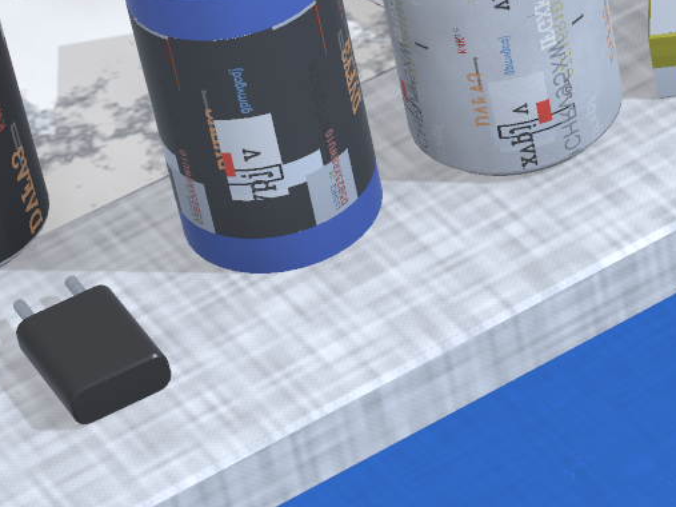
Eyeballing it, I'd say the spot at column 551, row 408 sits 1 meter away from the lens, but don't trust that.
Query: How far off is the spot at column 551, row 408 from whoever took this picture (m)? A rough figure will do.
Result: 2.6
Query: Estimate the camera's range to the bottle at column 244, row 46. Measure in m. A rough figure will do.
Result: 1.3
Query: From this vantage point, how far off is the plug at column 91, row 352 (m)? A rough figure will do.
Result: 1.3
